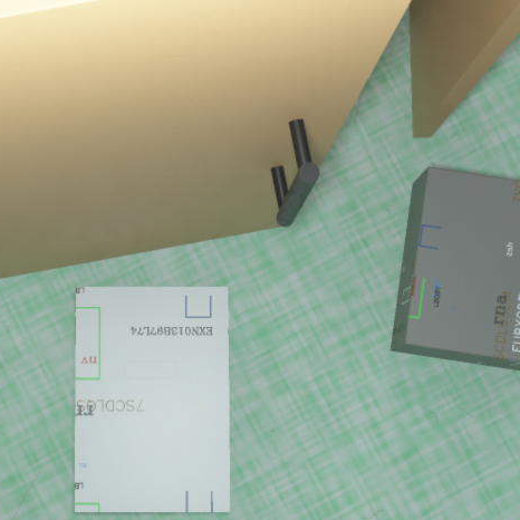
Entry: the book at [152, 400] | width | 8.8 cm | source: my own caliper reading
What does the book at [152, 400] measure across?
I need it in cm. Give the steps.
Physical size = 8.8 cm, as given
So the width is 8.8 cm.
